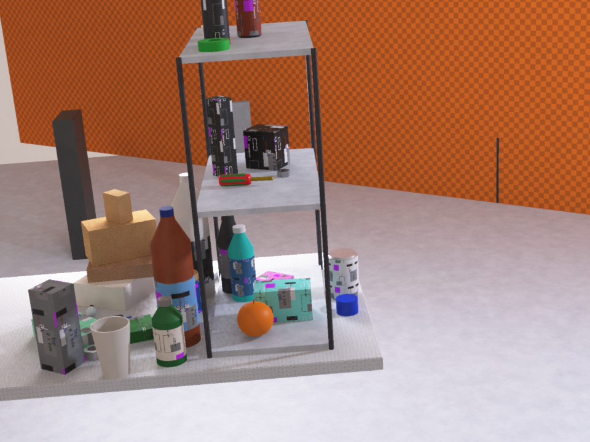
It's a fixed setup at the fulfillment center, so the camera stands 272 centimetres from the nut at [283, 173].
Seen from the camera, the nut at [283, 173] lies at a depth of 272 centimetres.
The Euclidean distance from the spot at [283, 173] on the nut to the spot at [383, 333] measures 207 centimetres.
